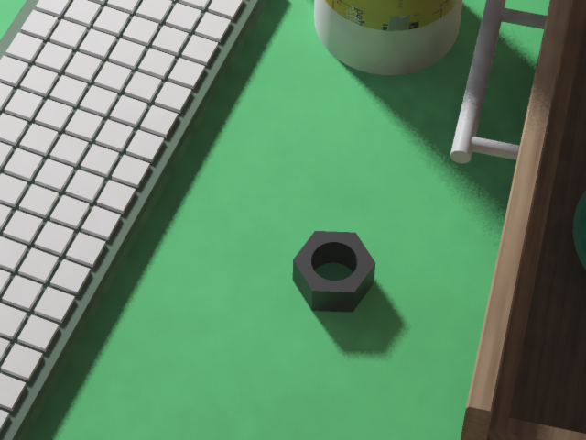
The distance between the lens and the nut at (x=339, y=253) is 40.1 inches.
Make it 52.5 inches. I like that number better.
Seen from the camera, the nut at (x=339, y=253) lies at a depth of 40.1 inches.
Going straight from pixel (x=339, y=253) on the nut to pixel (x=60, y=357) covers 6.4 inches.
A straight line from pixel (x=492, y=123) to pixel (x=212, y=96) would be 6.4 inches long.
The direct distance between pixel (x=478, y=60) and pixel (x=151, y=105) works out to 7.5 inches.
